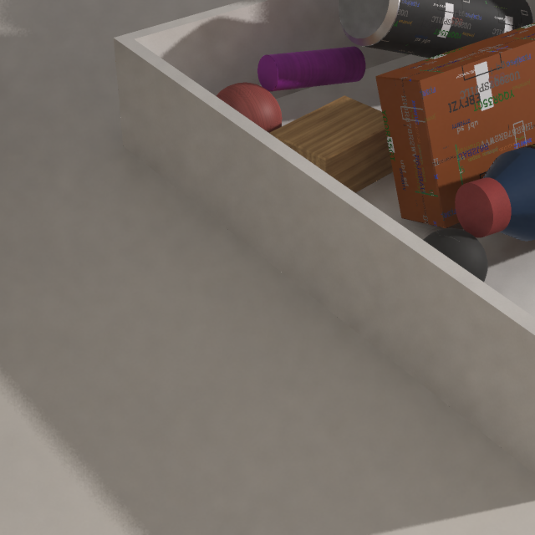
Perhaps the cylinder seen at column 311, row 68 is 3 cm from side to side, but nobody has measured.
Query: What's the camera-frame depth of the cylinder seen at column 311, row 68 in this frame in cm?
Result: I'd estimate 91 cm.
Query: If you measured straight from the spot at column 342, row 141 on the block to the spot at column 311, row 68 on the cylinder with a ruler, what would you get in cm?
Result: Around 7 cm, point to point.
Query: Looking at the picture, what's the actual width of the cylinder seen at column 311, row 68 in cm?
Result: It's about 2 cm across.
